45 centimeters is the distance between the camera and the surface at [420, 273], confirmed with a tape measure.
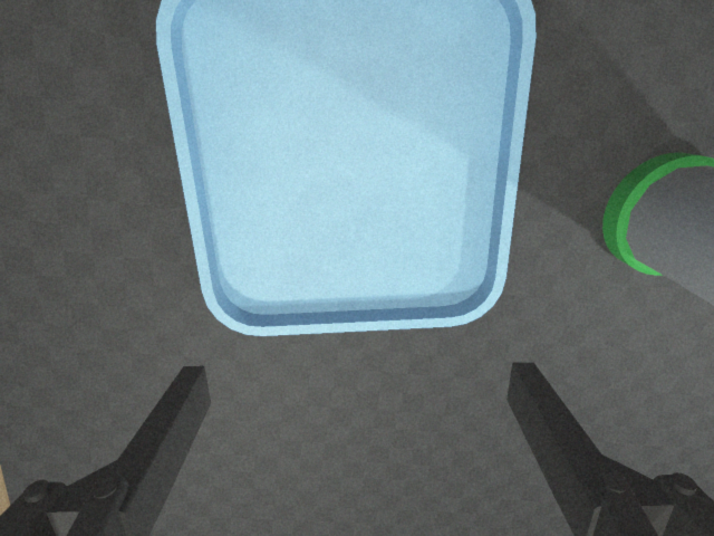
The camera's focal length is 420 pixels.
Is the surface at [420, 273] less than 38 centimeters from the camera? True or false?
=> false
